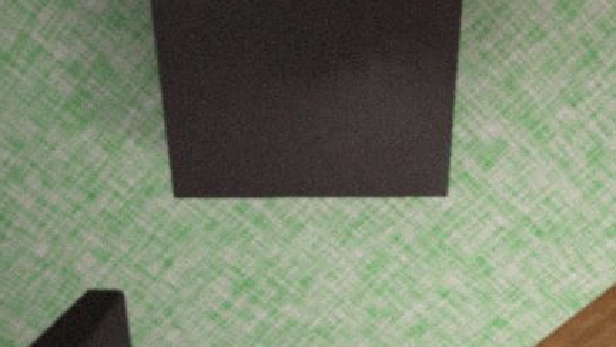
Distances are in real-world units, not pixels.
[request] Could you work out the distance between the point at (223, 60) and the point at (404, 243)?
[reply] 28.1 cm
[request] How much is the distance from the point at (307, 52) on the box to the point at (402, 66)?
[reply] 7.9 cm
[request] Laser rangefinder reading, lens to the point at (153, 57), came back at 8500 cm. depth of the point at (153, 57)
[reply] I think there's been a mix-up: it looks like 45.7 cm, not 8500 cm.
